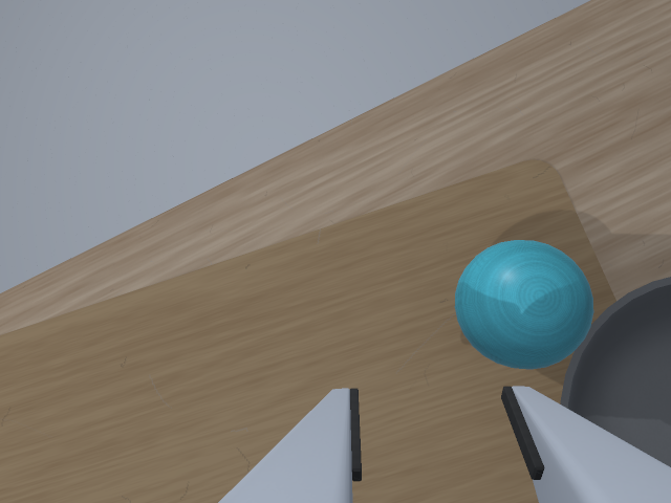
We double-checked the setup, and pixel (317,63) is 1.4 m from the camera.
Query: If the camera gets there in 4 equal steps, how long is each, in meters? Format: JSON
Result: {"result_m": 0.35}
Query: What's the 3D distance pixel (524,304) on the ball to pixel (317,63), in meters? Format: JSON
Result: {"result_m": 1.312}
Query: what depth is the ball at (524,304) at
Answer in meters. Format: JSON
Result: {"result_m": 0.237}
